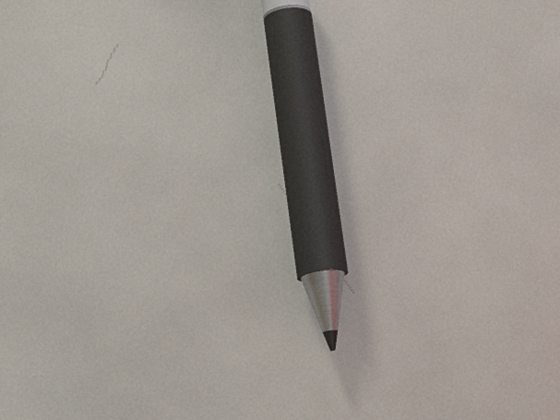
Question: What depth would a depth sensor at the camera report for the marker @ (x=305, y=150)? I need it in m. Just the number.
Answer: 0.411

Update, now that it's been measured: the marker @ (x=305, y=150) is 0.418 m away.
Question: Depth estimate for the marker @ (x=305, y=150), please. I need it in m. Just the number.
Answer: 0.418

